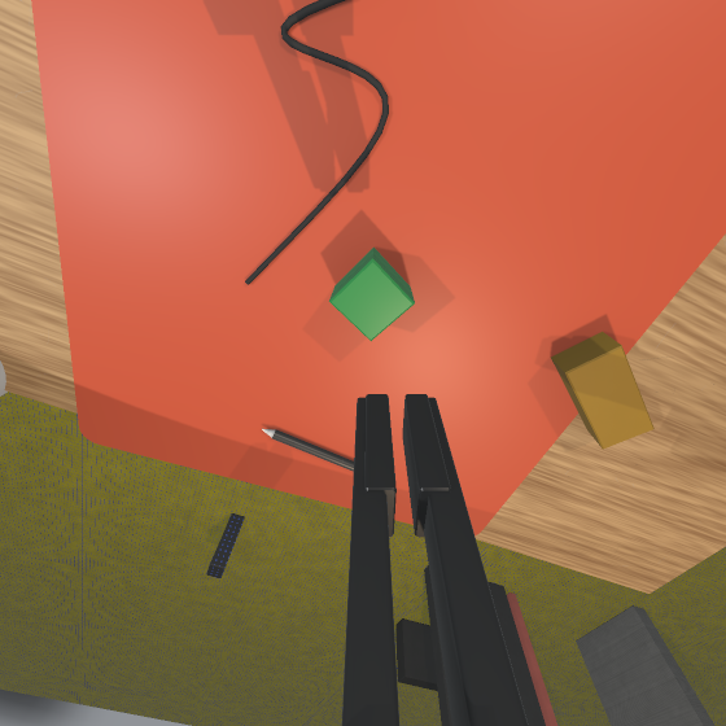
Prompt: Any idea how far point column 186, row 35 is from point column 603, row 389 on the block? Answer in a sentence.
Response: My estimate is 0.314 m.

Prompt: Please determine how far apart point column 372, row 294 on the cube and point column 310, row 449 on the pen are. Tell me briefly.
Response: Roughly 0.156 m in a straight line.

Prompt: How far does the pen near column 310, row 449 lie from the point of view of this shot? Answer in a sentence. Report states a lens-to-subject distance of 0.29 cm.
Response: 0.29 cm can't be right. It looks like about 0.289 m.

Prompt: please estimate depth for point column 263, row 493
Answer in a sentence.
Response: It's about 1.484 m away.

